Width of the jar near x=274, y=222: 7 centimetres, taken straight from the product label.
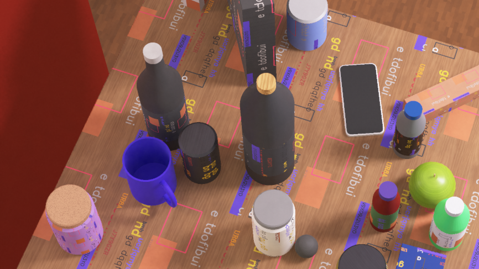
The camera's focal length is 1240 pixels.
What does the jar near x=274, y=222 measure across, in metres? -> 0.07
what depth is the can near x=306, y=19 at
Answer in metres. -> 2.23
